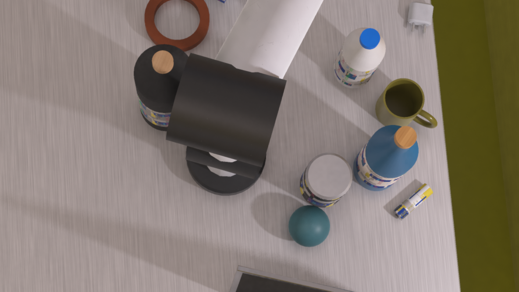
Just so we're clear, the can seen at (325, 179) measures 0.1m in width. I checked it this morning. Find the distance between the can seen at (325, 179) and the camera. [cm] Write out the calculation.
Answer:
Physical size = 10.0 cm, as given
Edges: (308, 164), (343, 195)
Size in the image = √((343 − 308)² + (195 − 164)²) = 47 px
Focal length ≈ 1270 px
Distance from the camera = focal length × physical size / size in the image = 1270 × 10.0 / 47 = 270.2 cm
